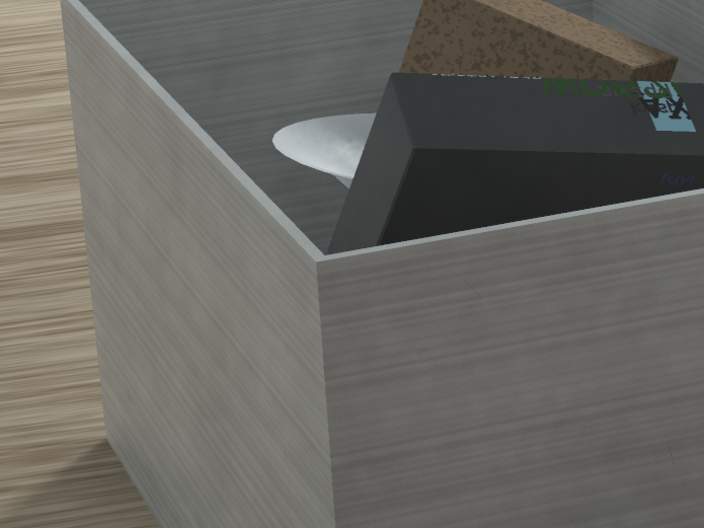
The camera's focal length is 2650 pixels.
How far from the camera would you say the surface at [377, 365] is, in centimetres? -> 86.3
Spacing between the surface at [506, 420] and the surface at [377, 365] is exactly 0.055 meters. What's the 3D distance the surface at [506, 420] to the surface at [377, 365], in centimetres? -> 5.5
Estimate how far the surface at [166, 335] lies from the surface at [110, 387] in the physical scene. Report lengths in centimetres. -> 15.5
